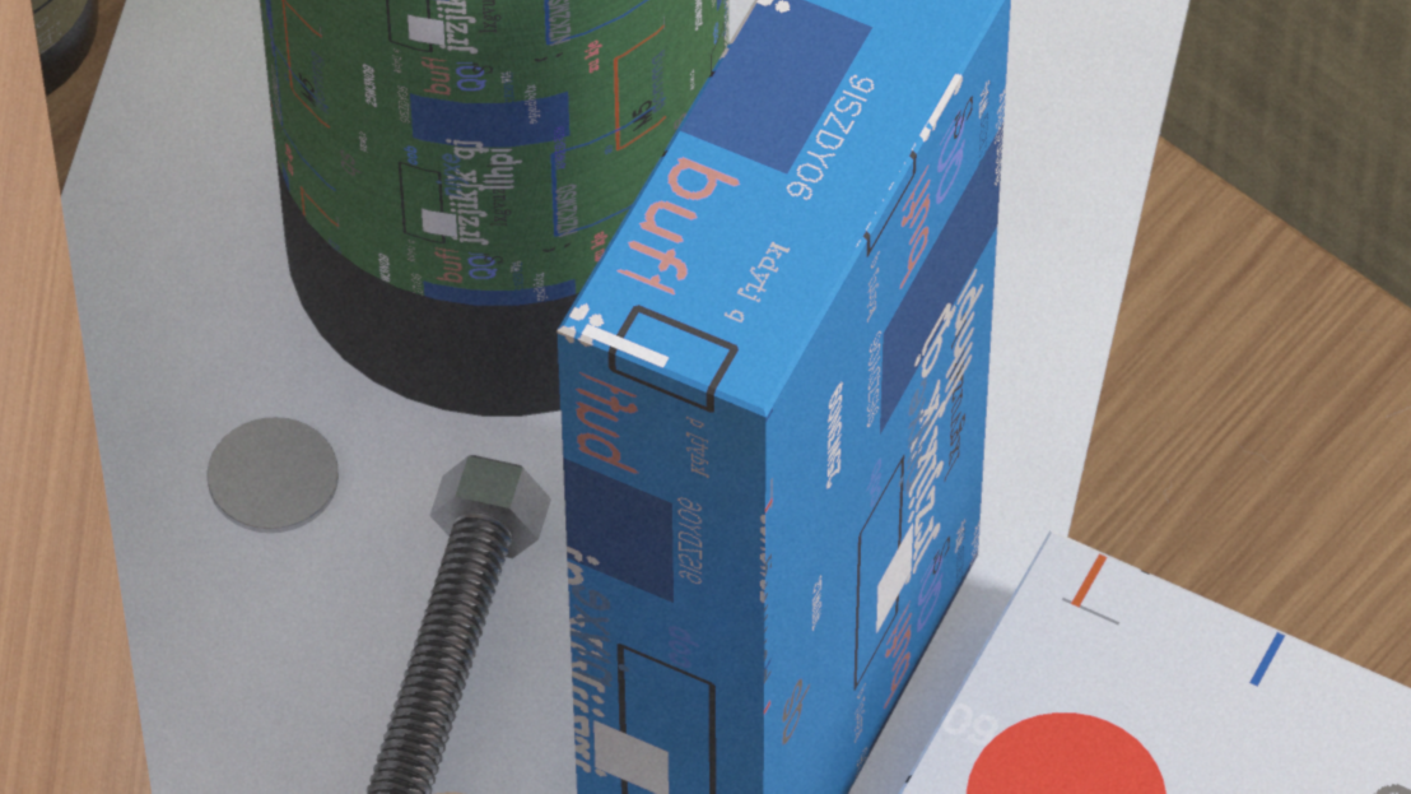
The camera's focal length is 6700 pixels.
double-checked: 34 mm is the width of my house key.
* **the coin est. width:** 25 mm.
